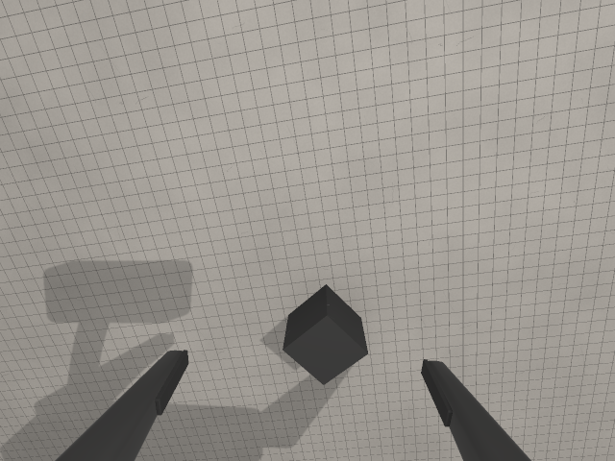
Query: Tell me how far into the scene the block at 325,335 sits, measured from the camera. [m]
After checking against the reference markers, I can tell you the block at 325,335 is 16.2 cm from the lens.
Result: 0.162 meters
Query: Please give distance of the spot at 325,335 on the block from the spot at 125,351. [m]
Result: About 0.138 meters
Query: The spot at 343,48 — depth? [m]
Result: About 0.146 meters
